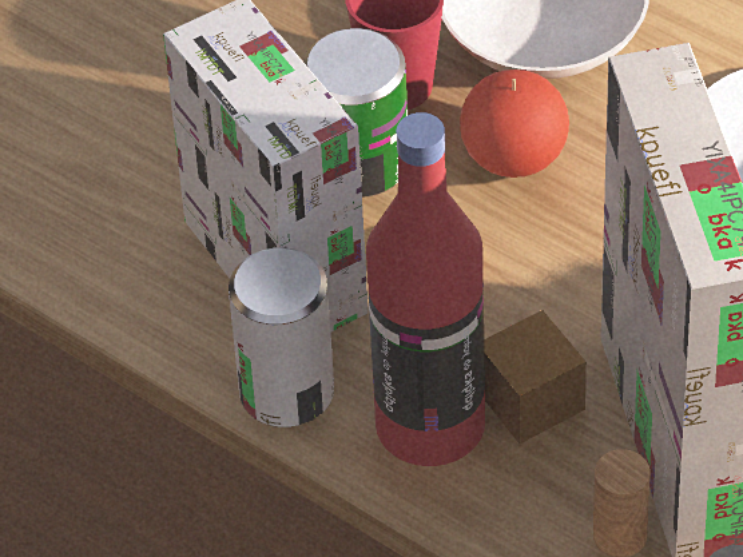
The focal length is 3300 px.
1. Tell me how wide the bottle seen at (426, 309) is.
About 0.07 m
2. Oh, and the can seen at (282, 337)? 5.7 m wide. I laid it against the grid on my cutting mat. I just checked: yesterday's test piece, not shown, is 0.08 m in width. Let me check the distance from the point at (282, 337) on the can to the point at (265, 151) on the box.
About 0.13 m
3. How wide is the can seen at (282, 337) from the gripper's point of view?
About 0.06 m, going by the photo. Is 5.7 m a typo?
